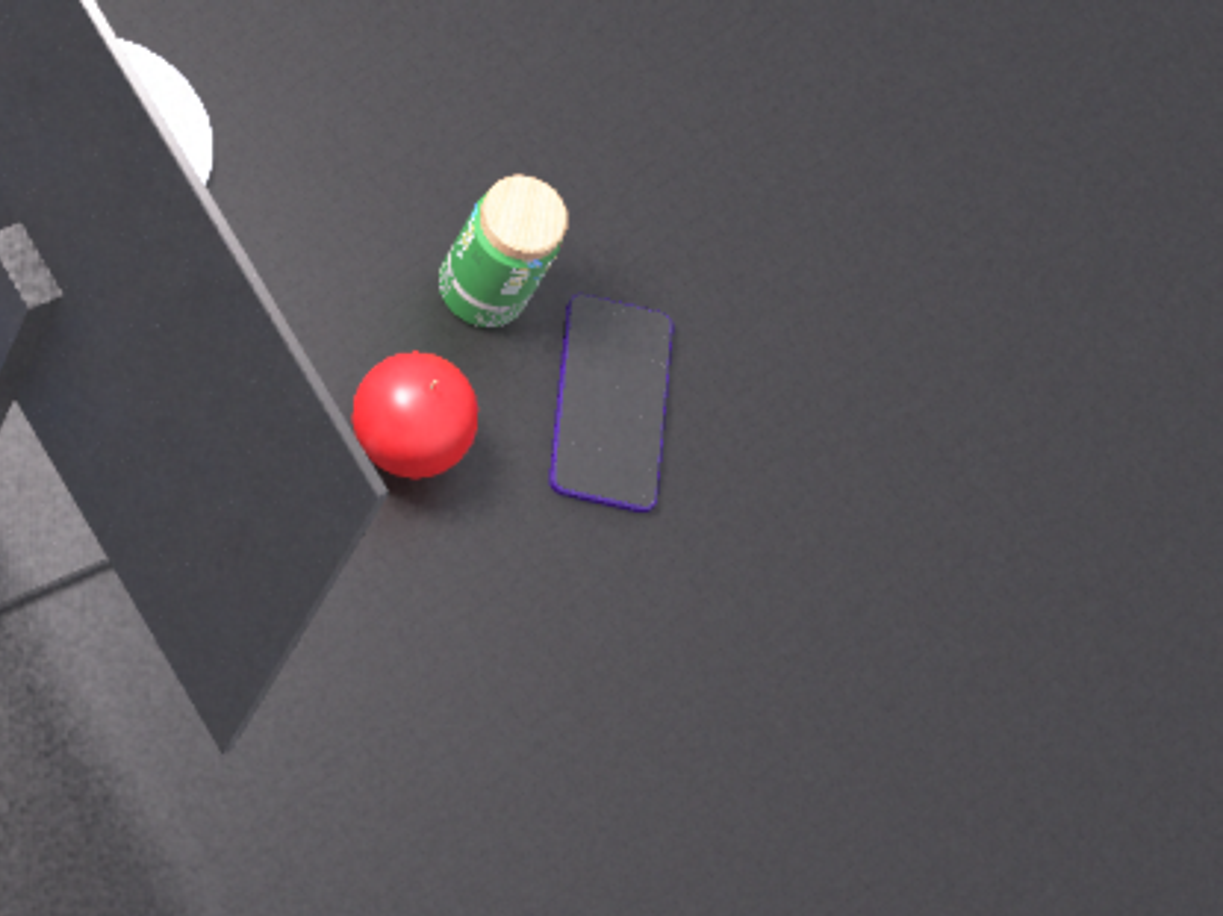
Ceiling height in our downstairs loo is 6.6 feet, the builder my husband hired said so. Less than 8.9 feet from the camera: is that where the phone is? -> no
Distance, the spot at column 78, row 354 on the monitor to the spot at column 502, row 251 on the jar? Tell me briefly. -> The distance is about 1.3 feet.
